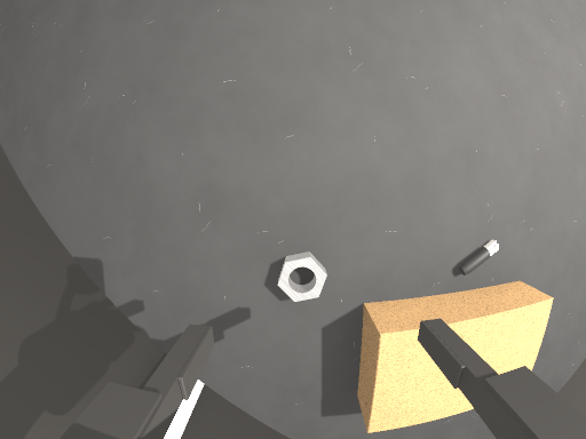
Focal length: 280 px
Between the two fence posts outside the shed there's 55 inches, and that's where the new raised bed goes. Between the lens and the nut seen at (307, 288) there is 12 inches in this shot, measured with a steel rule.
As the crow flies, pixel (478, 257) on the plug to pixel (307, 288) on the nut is 8 inches.
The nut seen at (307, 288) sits 12 inches from the camera.
